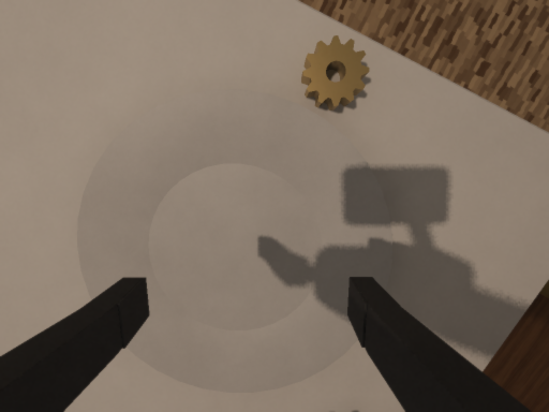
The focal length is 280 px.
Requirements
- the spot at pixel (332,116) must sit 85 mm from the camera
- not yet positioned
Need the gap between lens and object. Roughly 224 mm
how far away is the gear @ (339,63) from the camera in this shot Roughly 202 mm
